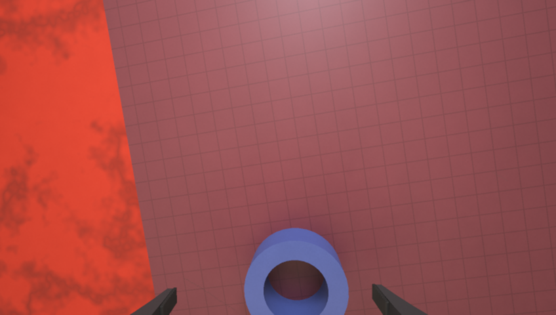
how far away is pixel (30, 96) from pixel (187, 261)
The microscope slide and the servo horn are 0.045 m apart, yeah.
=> 0.136 m
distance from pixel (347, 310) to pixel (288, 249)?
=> 0.056 m
